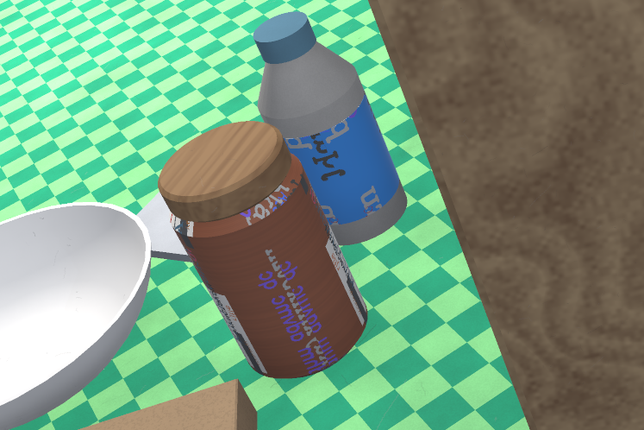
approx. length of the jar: 12.7 cm
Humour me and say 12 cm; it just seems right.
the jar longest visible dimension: 12.7 cm
